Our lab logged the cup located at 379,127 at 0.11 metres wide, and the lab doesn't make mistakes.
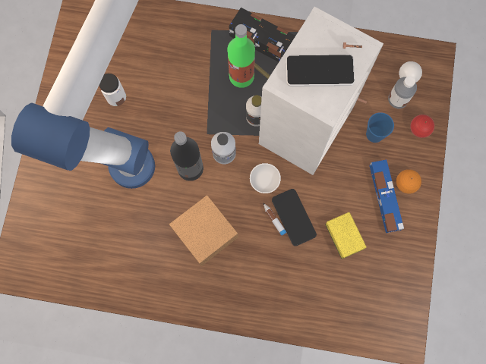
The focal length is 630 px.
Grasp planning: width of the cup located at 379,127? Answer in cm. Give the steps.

Real size = 11.0 cm (given)
Answer: 11.0 cm
